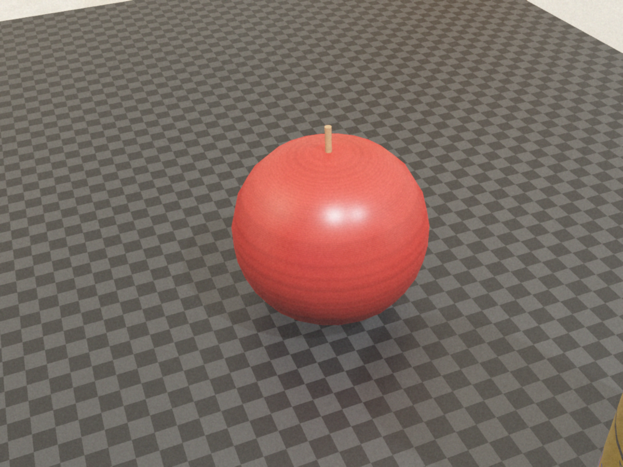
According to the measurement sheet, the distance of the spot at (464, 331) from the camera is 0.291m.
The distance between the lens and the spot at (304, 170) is 0.26m.
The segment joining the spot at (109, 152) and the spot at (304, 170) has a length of 0.188m.
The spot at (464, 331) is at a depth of 0.291m.
